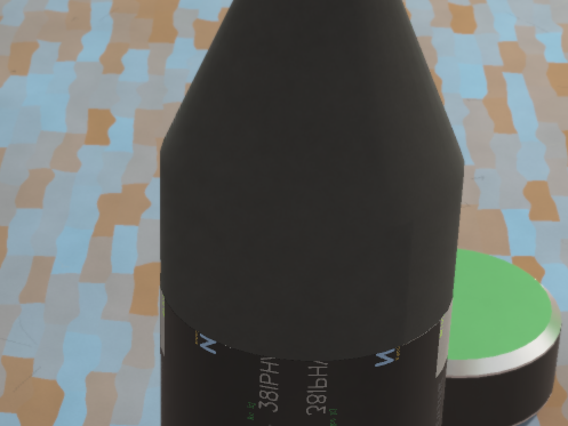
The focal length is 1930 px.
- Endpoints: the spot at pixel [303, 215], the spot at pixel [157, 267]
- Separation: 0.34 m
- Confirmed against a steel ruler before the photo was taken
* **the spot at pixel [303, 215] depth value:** 0.44 m
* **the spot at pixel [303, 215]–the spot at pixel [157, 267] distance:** 0.34 m
